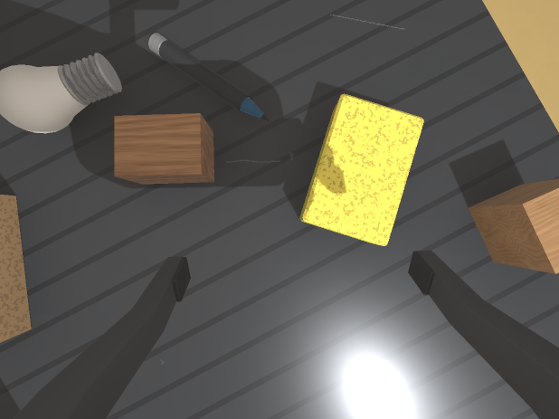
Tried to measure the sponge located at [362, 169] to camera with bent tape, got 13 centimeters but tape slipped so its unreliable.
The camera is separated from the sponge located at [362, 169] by 17 centimeters.
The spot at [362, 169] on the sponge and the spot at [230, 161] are 10 centimeters apart.
